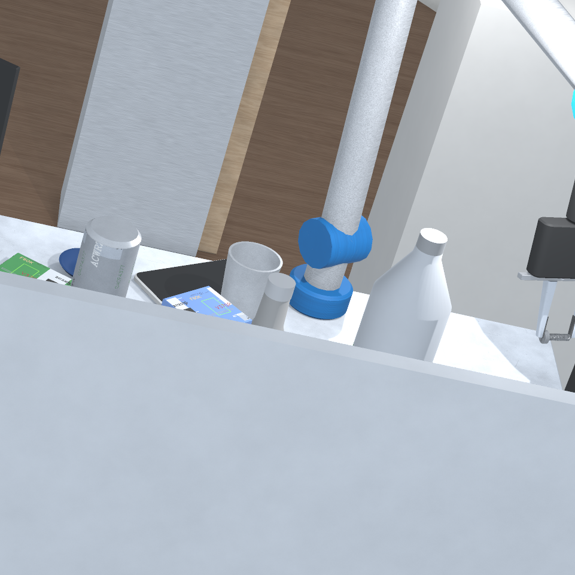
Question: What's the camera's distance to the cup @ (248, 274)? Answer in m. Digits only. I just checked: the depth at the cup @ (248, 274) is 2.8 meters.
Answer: 2.8

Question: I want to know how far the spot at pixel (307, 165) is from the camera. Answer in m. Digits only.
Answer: 5.36

